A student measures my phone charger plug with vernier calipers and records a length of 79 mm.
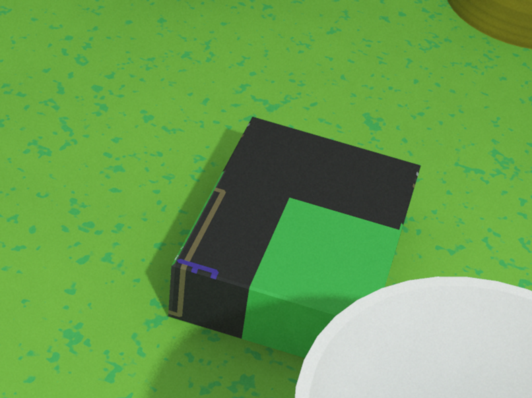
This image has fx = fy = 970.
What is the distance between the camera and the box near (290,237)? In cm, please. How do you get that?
Real size ≈ 7.0 cm
Opposite edges: (200, 212), (389, 269)
Apparent size = √((389 - 200)² + (269 - 212)²) = 197 px
Depth = focal length · real size / apparent size = 970 · 7.0 / 197 = 34.5 cm
